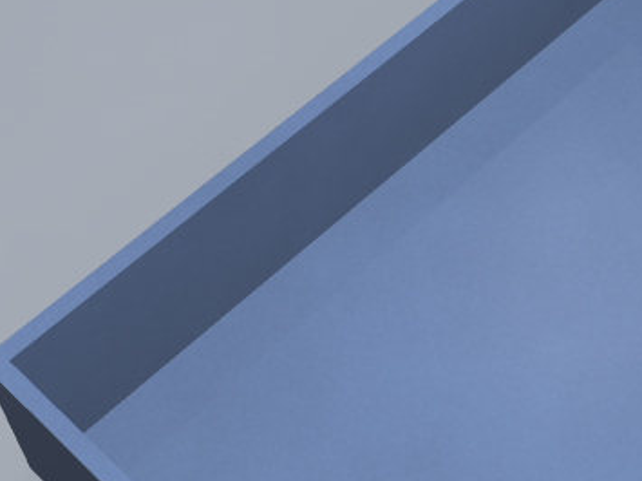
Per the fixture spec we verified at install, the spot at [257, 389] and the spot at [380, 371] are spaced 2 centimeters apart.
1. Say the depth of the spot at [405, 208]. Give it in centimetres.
28 centimeters
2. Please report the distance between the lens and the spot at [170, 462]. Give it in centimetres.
25 centimeters
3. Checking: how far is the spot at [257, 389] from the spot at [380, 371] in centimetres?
2 centimeters
